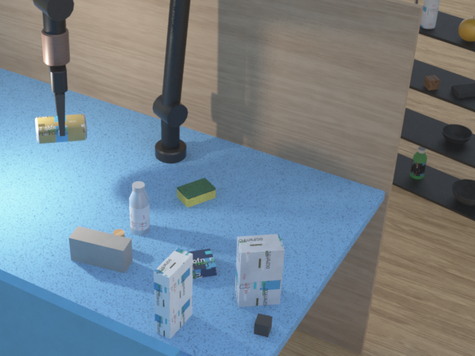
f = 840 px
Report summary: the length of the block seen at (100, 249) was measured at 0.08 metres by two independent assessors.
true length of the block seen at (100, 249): 0.08 metres
